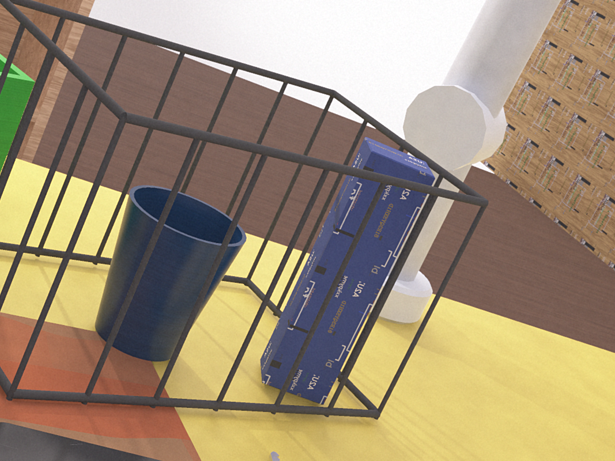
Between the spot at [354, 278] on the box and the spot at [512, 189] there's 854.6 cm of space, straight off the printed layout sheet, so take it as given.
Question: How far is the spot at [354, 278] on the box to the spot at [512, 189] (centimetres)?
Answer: 854.6 cm

